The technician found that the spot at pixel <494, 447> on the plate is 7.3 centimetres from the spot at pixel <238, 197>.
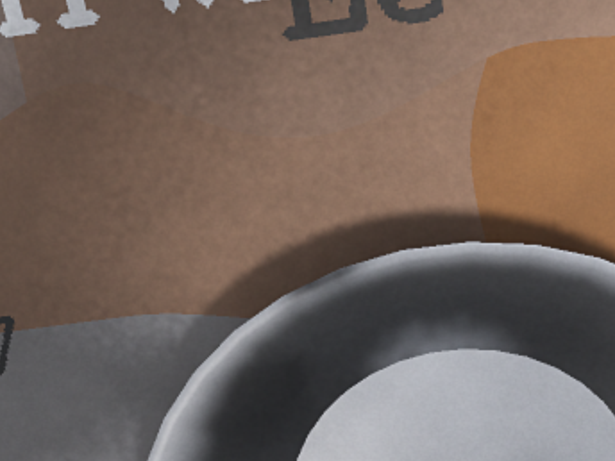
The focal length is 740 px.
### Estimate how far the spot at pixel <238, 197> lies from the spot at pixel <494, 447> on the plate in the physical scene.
7.3 centimetres

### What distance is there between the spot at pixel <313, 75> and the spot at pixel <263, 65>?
0.9 centimetres

